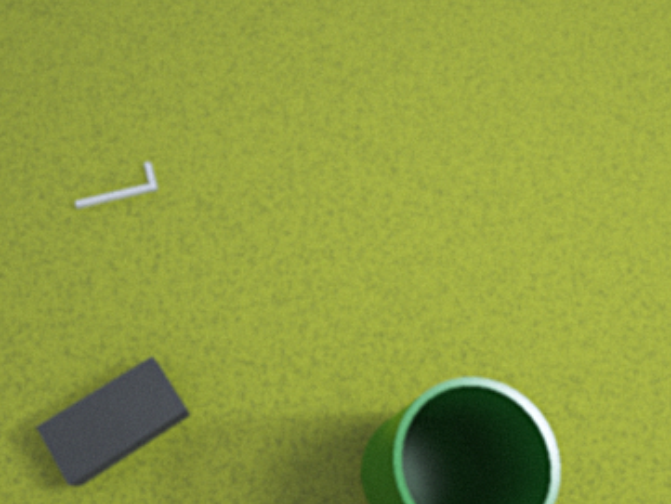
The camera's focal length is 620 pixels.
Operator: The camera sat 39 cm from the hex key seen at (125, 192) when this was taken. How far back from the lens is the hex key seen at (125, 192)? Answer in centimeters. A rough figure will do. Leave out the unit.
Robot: 39
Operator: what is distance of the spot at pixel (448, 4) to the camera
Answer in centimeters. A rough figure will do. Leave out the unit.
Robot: 48
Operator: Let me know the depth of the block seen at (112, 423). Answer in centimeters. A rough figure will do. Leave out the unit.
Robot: 32
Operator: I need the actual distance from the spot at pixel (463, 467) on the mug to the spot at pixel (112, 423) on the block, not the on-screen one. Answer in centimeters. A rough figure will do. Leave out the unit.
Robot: 20
